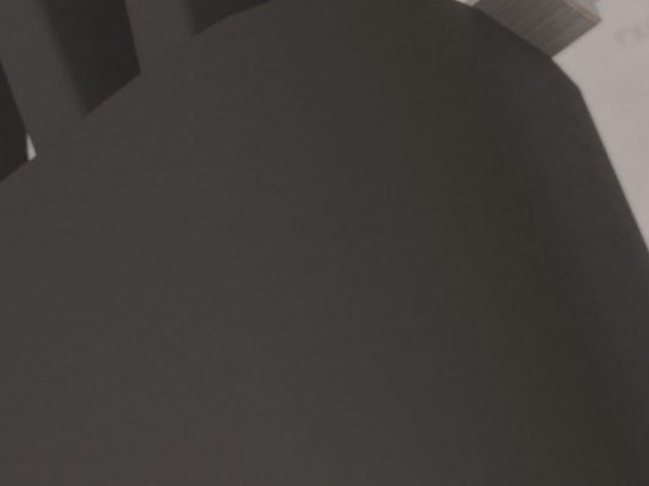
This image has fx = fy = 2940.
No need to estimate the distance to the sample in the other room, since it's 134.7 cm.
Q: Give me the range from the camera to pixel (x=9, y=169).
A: Seen from the camera, pixel (x=9, y=169) lies at a depth of 34.8 cm.
